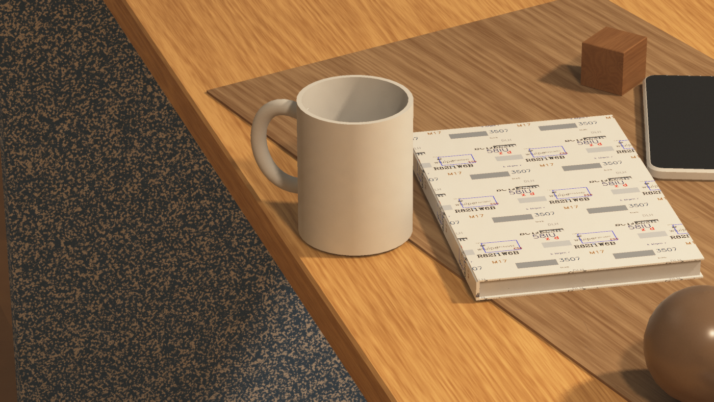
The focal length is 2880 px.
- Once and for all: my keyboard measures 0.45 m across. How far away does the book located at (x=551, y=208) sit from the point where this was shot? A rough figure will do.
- Looks like 1.8 m.
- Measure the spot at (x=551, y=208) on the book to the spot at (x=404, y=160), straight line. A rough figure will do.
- Approximately 0.1 m.
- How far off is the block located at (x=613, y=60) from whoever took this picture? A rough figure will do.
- Somewhere near 2 m.
